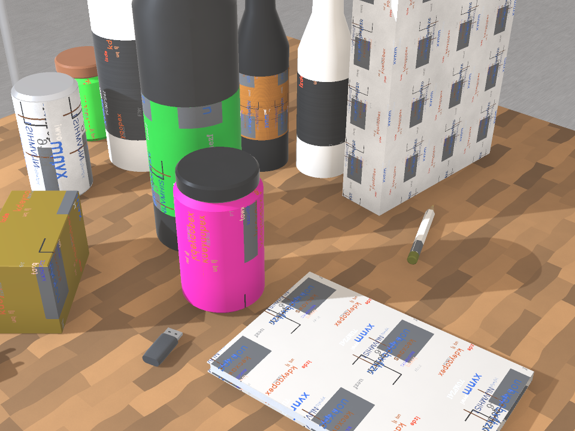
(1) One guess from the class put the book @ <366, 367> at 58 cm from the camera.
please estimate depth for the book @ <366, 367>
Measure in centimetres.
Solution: ~60.1 cm
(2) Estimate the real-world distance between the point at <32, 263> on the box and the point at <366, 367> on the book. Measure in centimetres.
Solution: ~27.6 cm
